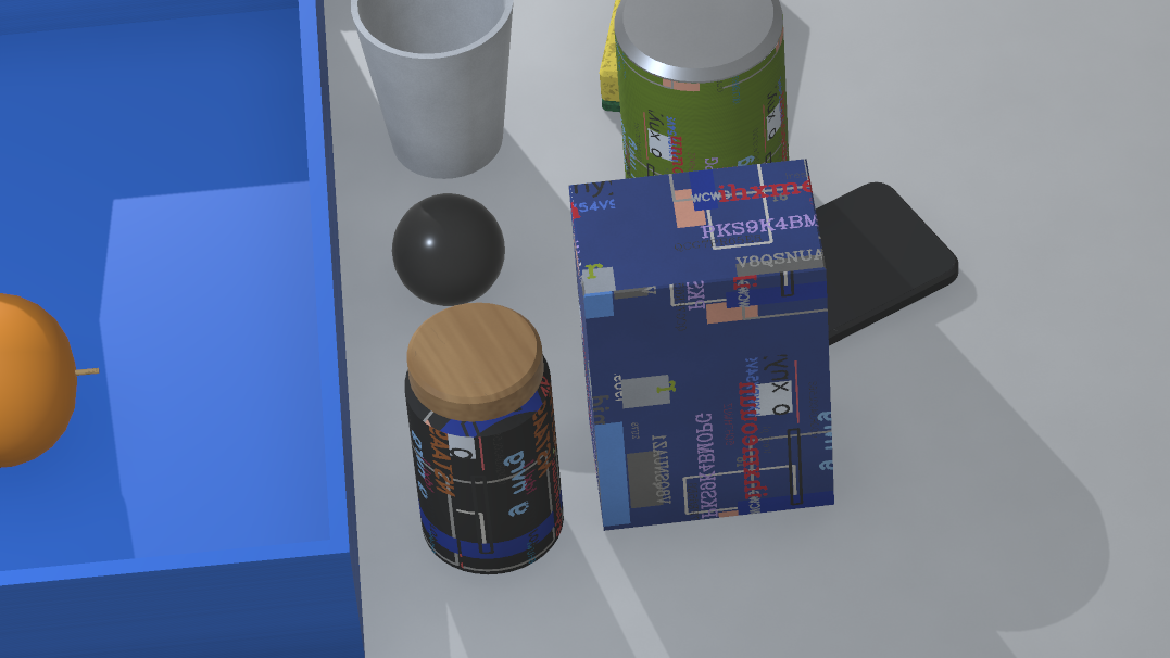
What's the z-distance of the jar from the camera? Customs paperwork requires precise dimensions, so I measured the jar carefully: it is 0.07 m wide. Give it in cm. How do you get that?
True size ≈ 7.0 cm (given)
Edges: (412, 445), (555, 431)
Size in the image = √((555 − 412)² + (445 − 431)²) = 144 px
Focal length ≈ 5390 px
Depth = focal length × true size / size in the image = 5390 × 7.0 / 144 = 262.0 cm
